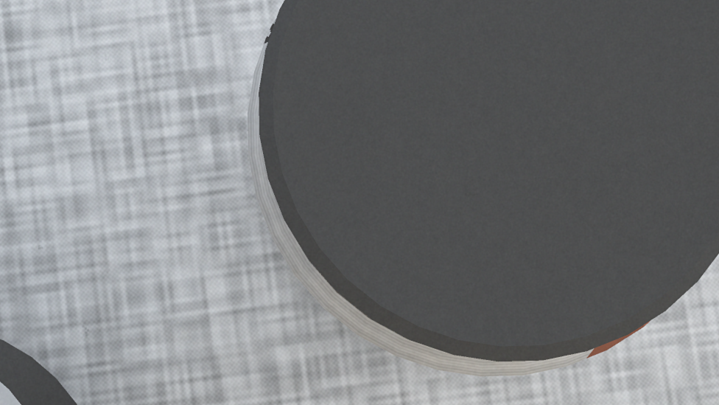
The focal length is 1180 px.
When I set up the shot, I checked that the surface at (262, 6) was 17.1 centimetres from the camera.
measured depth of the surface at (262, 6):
17.1 centimetres.
